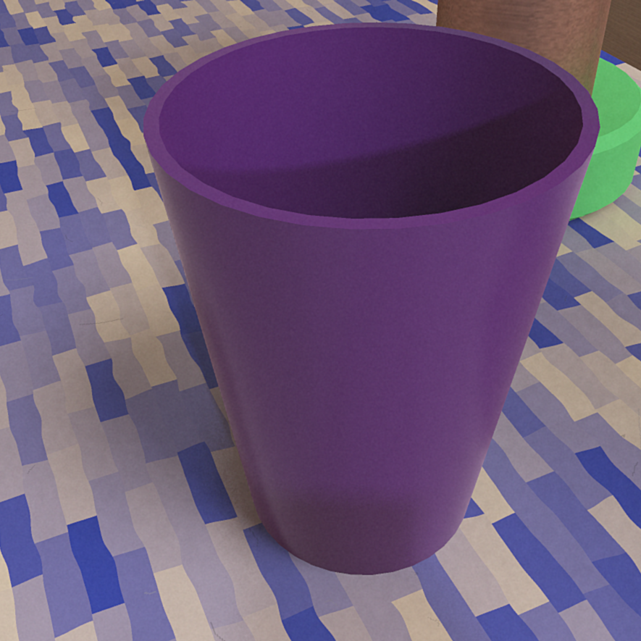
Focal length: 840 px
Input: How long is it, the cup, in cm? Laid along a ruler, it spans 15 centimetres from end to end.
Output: 15 centimetres
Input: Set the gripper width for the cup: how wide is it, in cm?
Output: ~10 centimetres
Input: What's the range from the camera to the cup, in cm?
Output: ~19 centimetres
